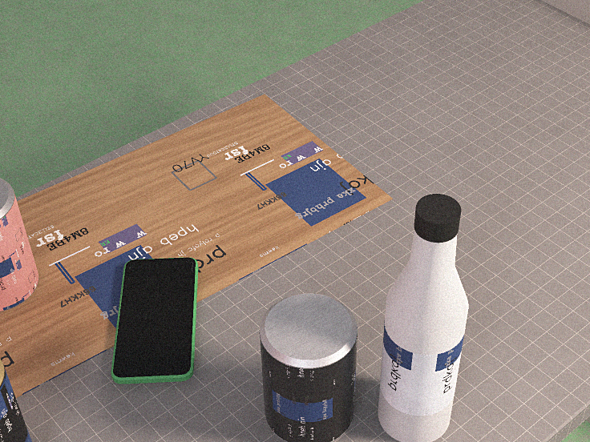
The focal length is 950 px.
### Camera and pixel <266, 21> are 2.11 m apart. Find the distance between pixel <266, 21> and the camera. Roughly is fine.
It's 2.11 m away.

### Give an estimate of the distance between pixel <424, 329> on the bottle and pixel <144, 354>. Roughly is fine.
0.23 m

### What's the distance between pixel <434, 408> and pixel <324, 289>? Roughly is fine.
0.16 m

